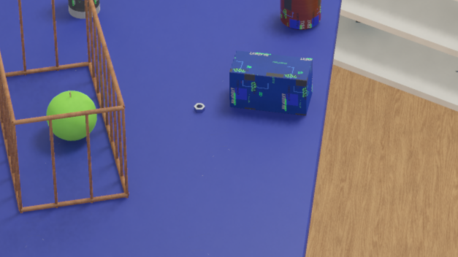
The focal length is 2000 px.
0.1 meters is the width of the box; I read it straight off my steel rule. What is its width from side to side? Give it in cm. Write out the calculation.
True size ≈ 10.0 cm (as stated)
There's nothing to calculate: the width is 10.0 cm.
